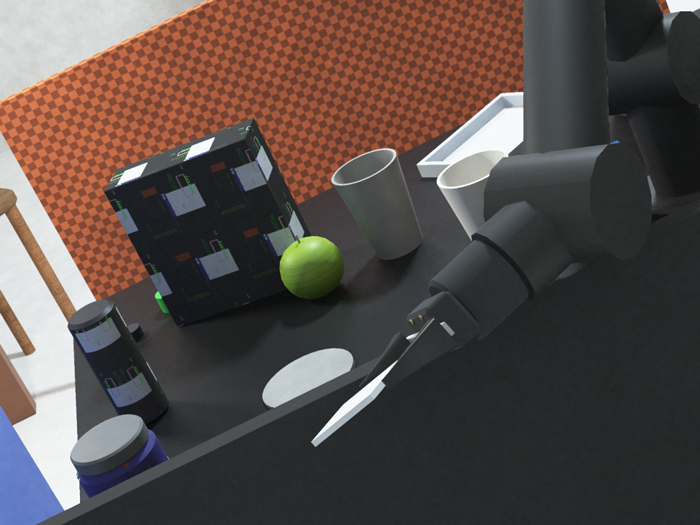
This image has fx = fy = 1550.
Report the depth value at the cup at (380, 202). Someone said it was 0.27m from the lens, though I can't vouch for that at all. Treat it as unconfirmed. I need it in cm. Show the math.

Real span ≈ 6.6 cm
Edges: (352, 215), (409, 196)
Apparent span = √((409 - 352)² + (215 - 196)²) = 60 px
Depth = focal length × real span / apparent span = 1550 × 6.6 / 60 = 170.5 cm
